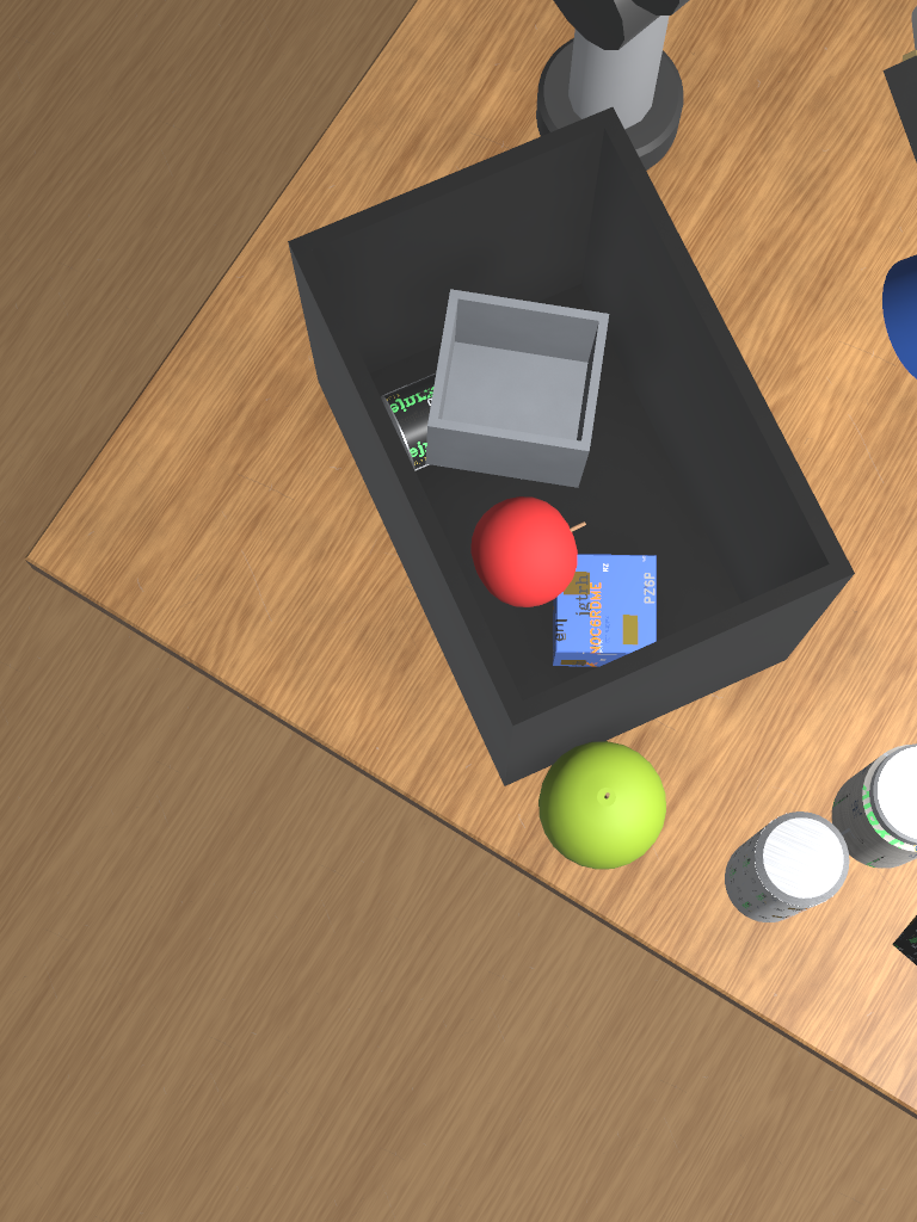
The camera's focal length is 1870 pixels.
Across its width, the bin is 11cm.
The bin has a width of 11cm.
